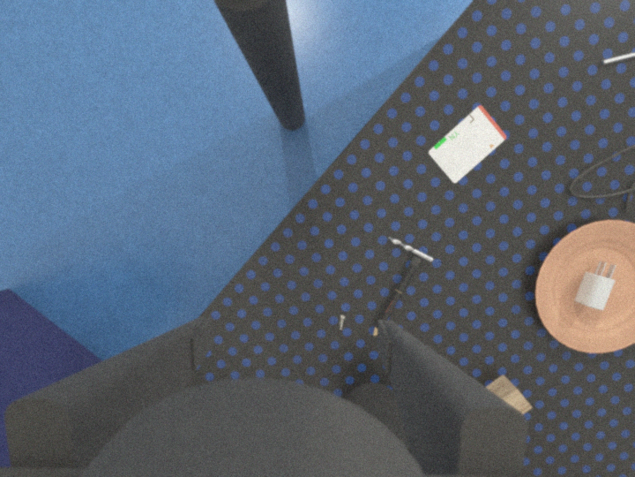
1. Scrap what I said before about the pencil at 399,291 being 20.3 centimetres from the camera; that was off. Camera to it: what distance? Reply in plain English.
Seen from the camera, the pencil at 399,291 lies at a depth of 43.9 centimetres.
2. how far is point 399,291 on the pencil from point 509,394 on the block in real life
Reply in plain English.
A string stretched from point 509,394 on the block to point 399,291 on the pencil would measure 19.5 centimetres.
